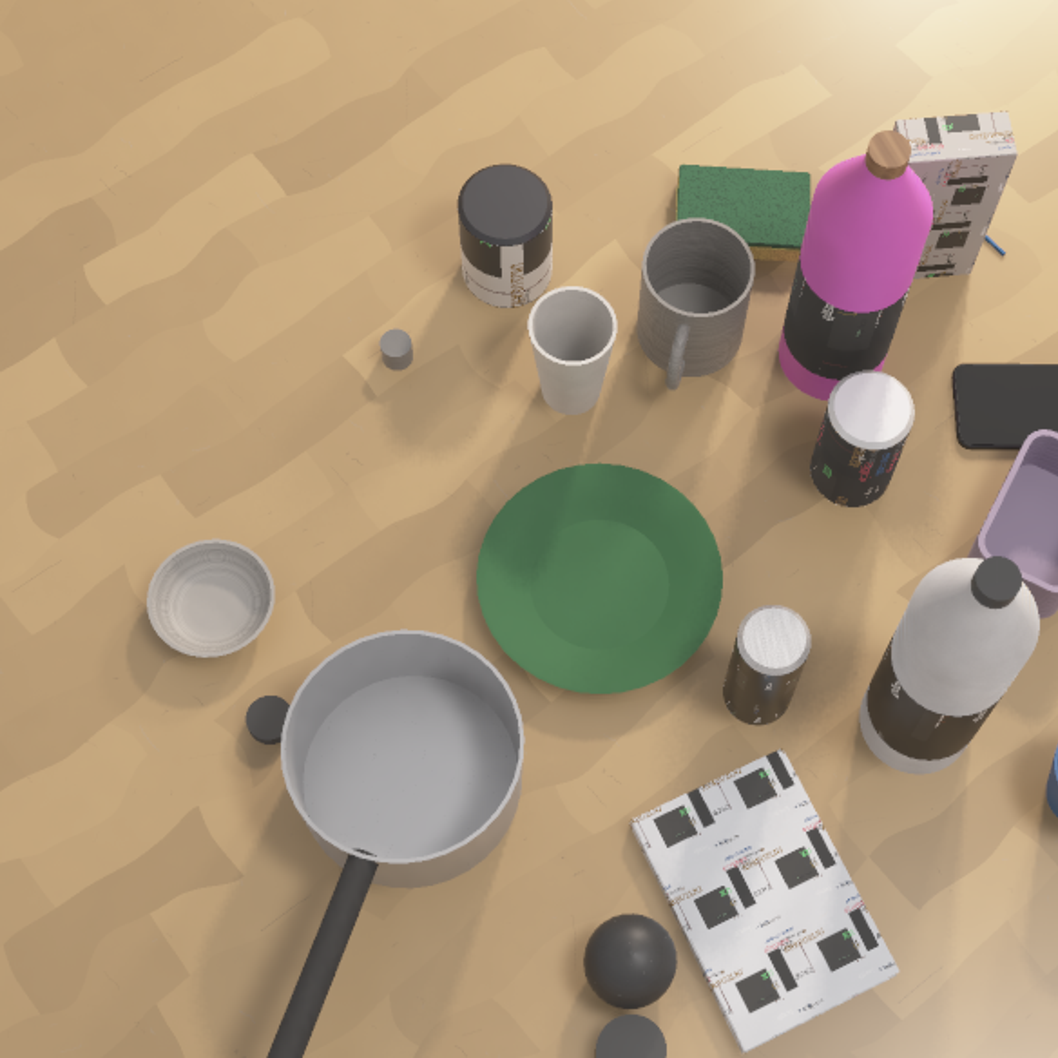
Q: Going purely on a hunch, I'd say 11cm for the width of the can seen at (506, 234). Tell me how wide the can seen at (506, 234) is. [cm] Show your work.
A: Distance ~ 158.2 cm
Endpoints: (461, 236), (551, 236)
Size in the image = 551 - 461 = 90 px
Focal length ~ 2020 px
Real size = distance * size in the image / focal length = 158.2 * 90 / 2020 = 7.0 cm
